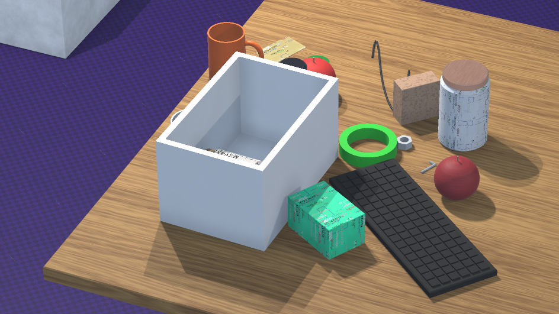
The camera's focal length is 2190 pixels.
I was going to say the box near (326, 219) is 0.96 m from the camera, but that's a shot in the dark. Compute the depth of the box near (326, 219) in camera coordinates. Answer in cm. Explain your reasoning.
Actual span: about 9.8 cm
Endpoints: (307, 241), (344, 197)
Span in the image = sqrt((344 - 307)^2 + (241 - 197)^2) = 57 px
Depth = focal length * actual span / span in the image = 2190 * 9.8 / 57 = 376.5 cm
